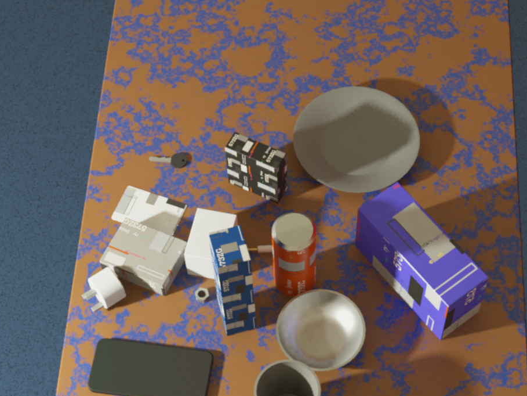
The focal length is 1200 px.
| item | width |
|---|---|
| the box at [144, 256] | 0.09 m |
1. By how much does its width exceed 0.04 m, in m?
0.05 m
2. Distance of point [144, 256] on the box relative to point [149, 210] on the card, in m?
roughly 0.08 m
